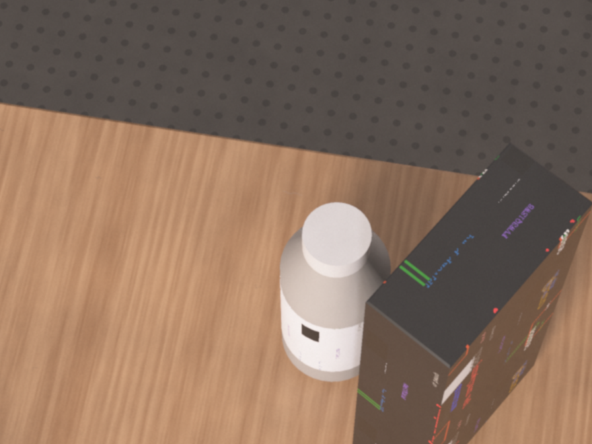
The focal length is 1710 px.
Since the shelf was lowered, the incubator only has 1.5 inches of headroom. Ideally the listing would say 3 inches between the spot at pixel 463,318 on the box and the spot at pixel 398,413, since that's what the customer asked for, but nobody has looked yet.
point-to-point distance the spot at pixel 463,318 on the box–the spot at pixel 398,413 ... 4 inches
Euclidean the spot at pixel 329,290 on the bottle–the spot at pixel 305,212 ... 5 inches
